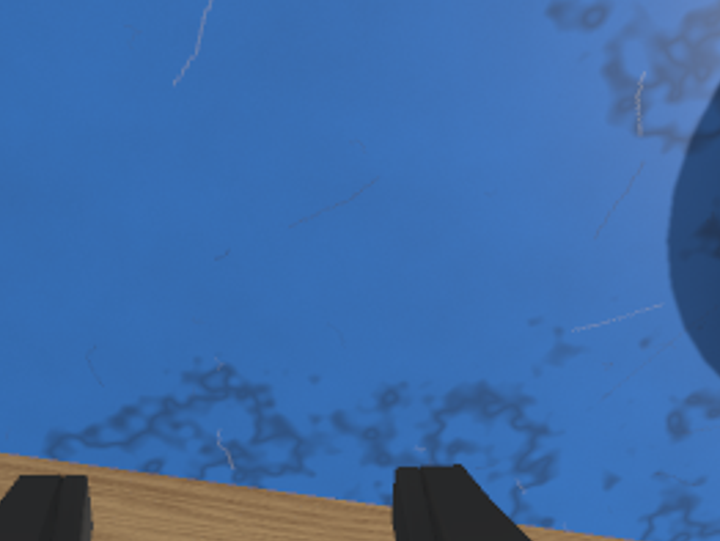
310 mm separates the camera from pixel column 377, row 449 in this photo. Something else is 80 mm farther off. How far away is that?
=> 390 mm
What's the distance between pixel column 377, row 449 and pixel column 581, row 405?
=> approximately 56 mm
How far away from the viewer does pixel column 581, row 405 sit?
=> approximately 310 mm
